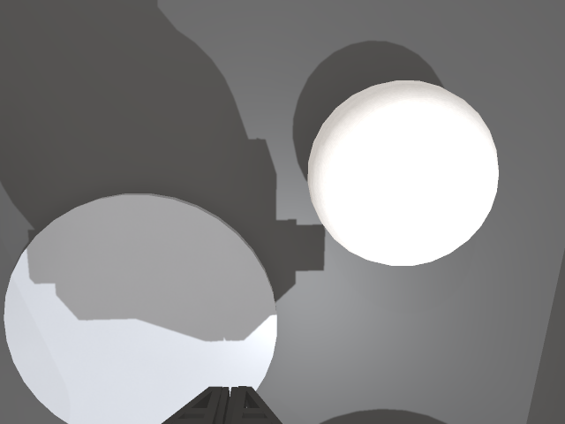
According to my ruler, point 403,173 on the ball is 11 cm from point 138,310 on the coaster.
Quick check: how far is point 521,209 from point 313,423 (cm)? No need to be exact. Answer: 12 cm.
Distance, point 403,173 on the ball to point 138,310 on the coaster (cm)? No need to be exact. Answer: 11 cm.
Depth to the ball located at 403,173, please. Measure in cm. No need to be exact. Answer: 11 cm.
